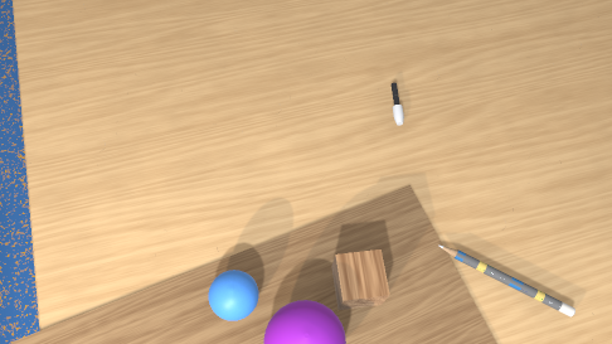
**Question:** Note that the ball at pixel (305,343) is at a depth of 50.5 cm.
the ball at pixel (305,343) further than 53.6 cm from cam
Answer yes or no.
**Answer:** No.

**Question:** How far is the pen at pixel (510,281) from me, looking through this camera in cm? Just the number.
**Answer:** 61.3

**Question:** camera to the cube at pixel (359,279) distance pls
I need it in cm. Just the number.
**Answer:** 56.7

